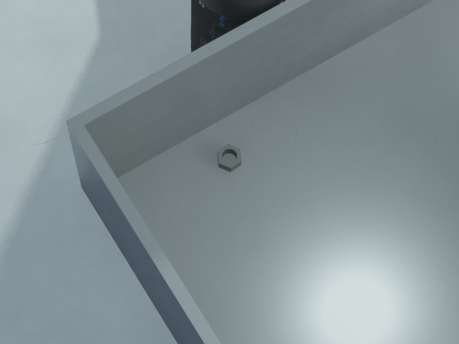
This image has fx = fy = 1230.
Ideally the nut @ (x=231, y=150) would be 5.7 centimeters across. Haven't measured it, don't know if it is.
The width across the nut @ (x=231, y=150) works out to 1.6 centimeters.
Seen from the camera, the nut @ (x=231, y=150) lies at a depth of 86.6 centimeters.
